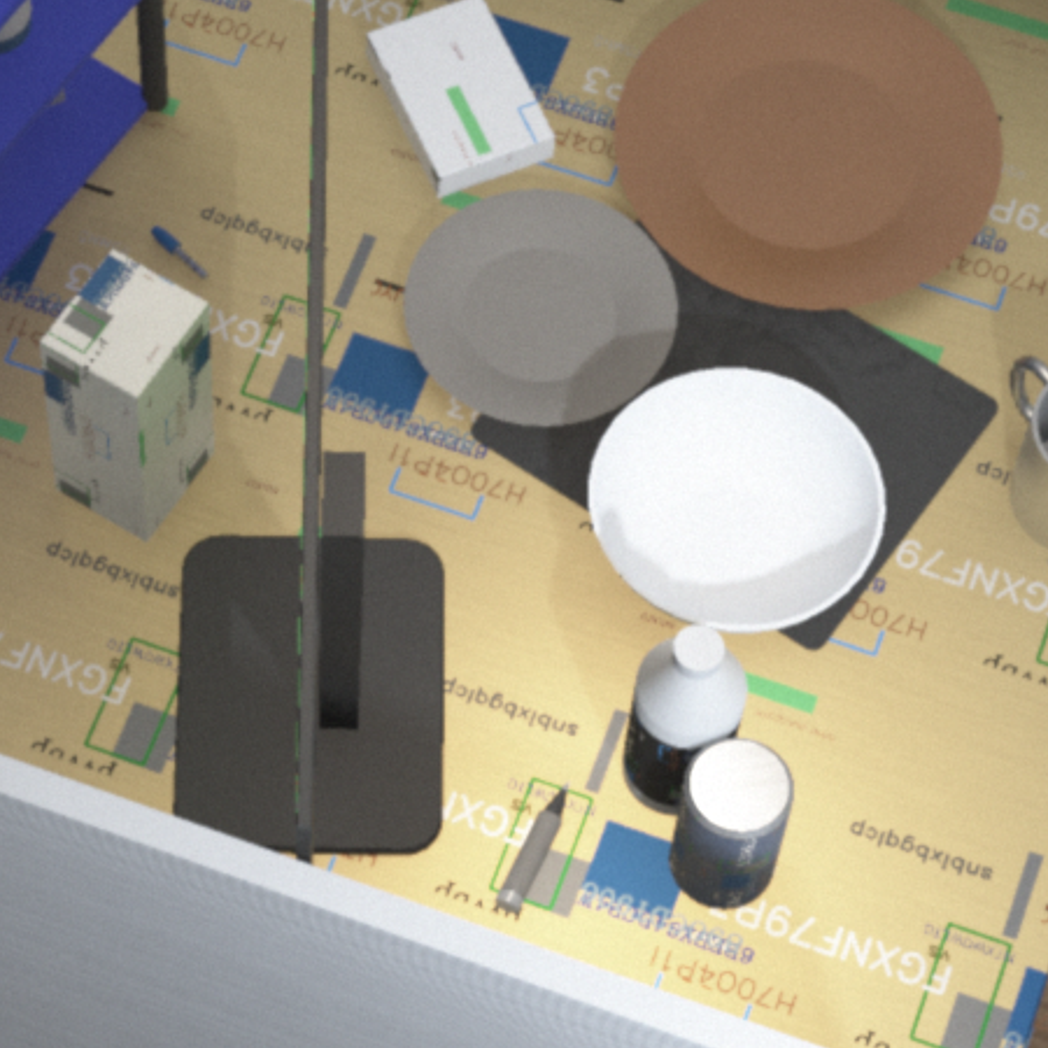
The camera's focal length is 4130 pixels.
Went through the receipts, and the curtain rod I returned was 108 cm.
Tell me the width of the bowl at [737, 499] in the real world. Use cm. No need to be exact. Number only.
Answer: 18
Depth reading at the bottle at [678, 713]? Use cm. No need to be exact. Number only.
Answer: 248
